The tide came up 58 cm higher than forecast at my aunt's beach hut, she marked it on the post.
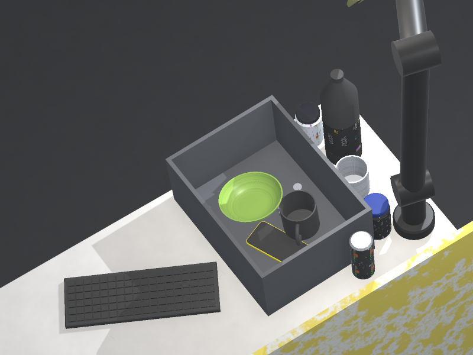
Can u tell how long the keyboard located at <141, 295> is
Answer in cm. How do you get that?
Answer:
Depth ≈ 470.6 cm
Edges: (64, 303), (218, 286)
Apparent span = √((218 − 64)² + (303 − 286)²) = 155 px
Focal length ≈ 2040 px
Physical span = depth × apparent span / focal length = 470.6 × 155 / 2040 = 35.8 cm
